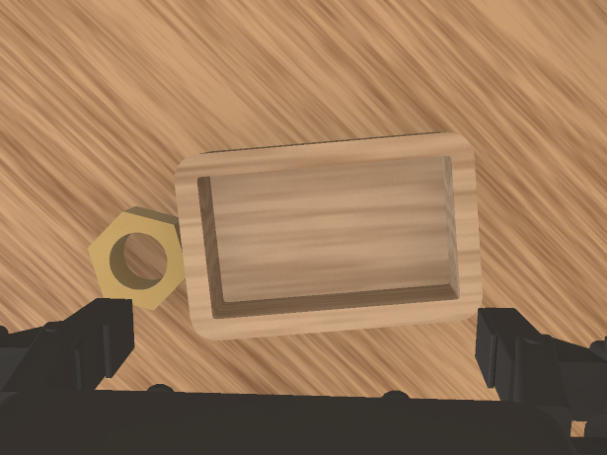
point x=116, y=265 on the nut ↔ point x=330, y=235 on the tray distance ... 79 mm
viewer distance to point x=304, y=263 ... 270 mm
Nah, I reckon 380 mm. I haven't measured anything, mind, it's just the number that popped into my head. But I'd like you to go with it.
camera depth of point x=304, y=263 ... 270 mm
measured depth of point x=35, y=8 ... 265 mm
